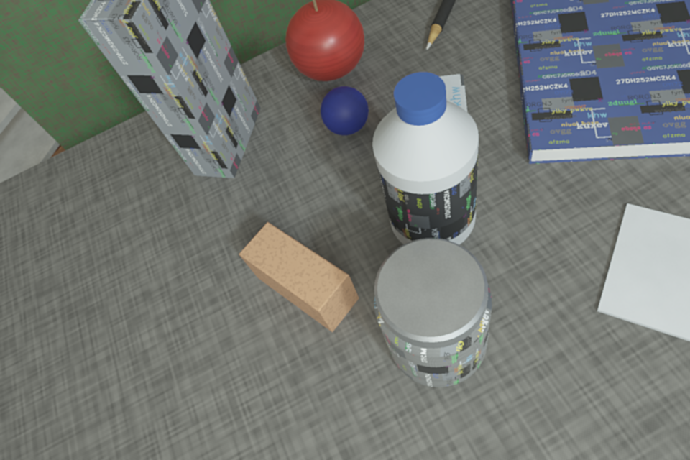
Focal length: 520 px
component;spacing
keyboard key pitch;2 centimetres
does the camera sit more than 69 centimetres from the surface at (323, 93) no
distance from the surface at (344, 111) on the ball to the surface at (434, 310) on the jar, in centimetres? ~22 centimetres
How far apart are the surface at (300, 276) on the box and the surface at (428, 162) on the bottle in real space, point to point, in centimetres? ~12 centimetres
